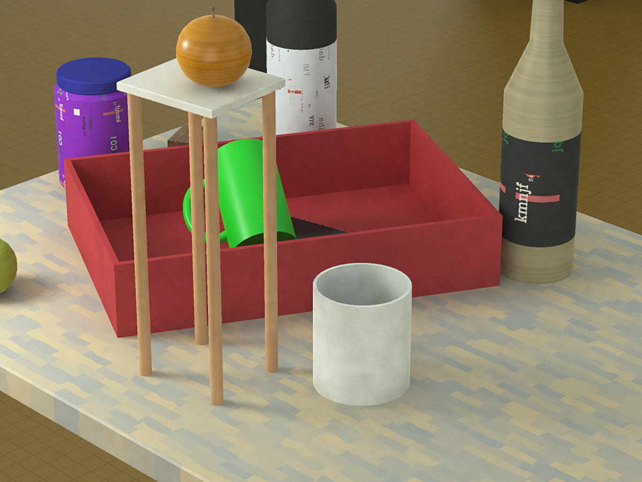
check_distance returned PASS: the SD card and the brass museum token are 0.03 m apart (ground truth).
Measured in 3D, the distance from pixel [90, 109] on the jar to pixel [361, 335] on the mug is 0.52 m.
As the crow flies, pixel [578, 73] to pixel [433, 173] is 2.54 m.
